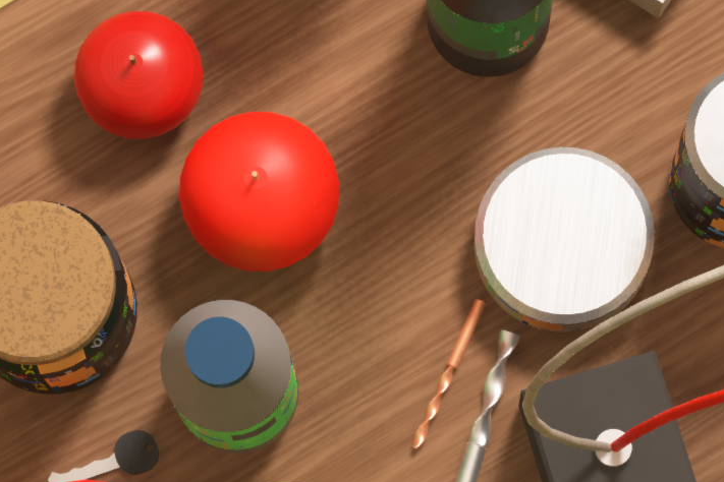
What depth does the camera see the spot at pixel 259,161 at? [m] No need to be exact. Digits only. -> 1.7
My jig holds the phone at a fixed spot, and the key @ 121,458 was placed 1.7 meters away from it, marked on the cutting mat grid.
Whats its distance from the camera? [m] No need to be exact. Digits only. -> 1.7
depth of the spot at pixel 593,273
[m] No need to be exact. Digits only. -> 1.7
